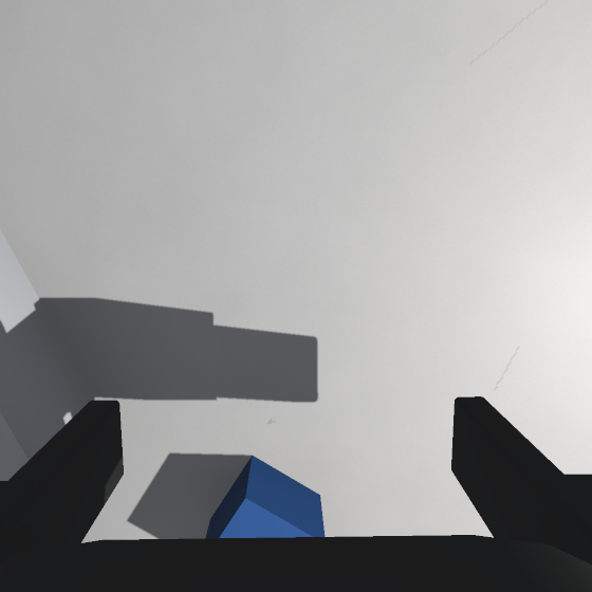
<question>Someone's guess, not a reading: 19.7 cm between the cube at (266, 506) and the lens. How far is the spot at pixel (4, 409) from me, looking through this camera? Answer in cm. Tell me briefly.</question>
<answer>In camera coordinates, the spot at pixel (4, 409) has a depth of 13.5 cm.</answer>
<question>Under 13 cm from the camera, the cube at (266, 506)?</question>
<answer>no</answer>
